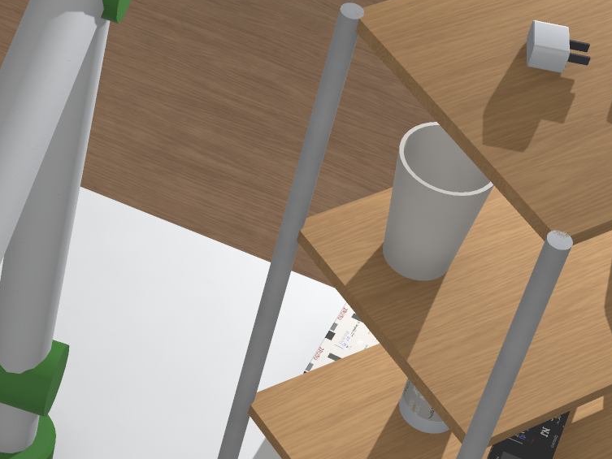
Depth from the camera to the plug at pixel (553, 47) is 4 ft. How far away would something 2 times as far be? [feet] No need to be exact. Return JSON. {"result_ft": 8}
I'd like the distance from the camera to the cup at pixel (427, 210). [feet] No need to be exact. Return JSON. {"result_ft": 4}
